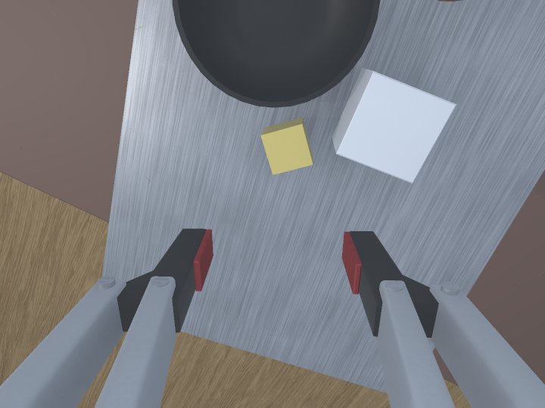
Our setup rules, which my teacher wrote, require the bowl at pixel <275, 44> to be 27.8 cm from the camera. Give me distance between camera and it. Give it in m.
Approximately 0.209 metres
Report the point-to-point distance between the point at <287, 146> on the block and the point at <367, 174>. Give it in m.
Approximately 0.06 metres
